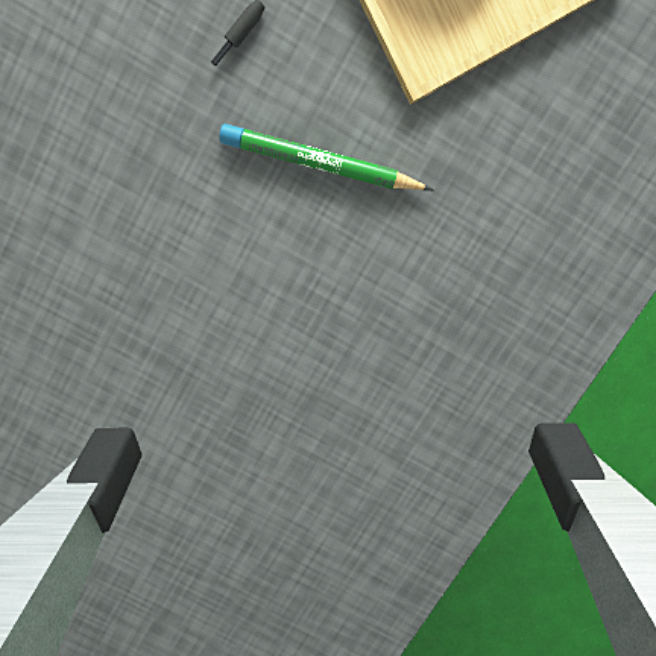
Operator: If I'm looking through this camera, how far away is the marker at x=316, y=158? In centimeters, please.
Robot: 30.1 cm
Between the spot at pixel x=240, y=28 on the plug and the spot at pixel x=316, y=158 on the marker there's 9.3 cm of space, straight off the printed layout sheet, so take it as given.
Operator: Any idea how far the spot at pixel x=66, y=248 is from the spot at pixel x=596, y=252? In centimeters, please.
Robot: 37.2 cm
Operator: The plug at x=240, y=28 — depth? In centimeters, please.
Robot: 28 cm
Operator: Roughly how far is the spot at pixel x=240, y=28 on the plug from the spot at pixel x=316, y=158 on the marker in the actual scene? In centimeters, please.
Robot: 9.3 cm
